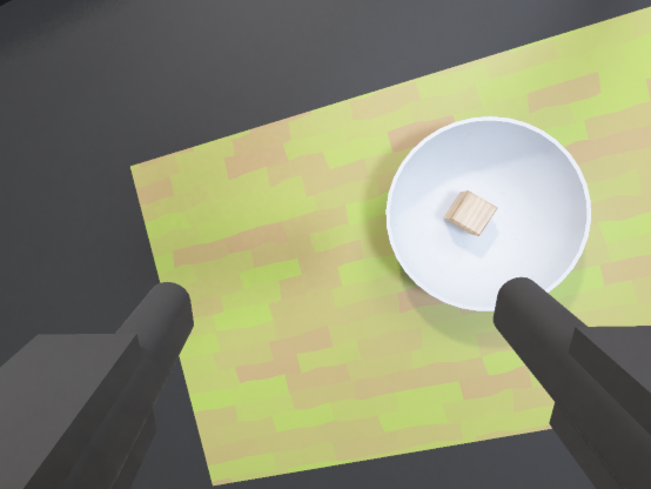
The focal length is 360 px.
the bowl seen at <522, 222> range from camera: 338 mm
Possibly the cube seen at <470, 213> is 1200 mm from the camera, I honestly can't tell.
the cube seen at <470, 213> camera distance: 317 mm
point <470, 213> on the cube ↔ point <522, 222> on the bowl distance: 60 mm
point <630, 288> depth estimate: 342 mm
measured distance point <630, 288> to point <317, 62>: 364 mm
